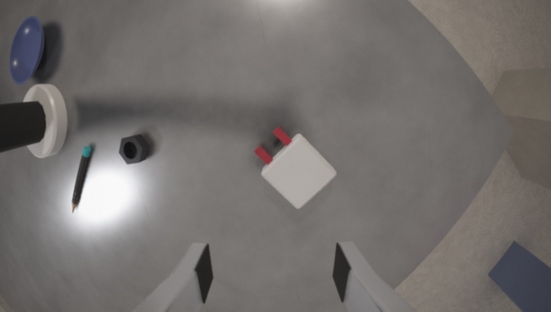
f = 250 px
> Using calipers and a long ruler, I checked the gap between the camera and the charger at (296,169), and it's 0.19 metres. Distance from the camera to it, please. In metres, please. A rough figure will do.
0.19 metres
